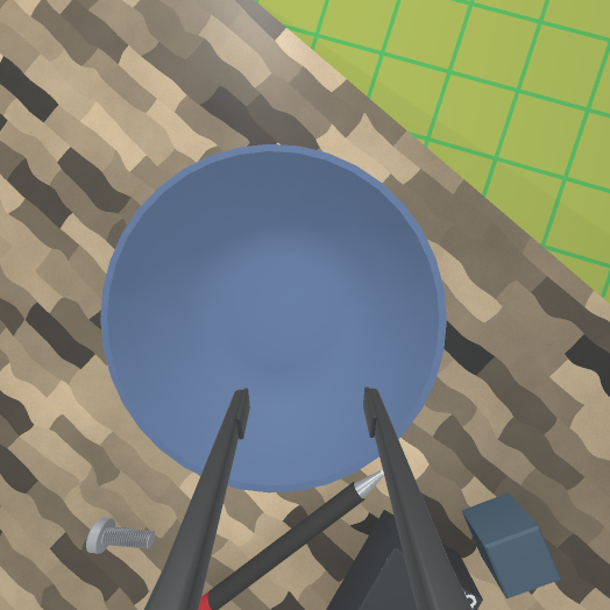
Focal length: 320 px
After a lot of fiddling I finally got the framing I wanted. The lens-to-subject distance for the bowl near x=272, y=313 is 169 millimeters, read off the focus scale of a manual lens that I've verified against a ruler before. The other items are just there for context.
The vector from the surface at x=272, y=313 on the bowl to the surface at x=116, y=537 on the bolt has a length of 143 millimeters.
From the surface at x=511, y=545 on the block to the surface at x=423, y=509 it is 109 millimeters.
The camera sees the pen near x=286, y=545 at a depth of 166 millimeters.
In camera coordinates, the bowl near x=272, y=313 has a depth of 169 millimeters.
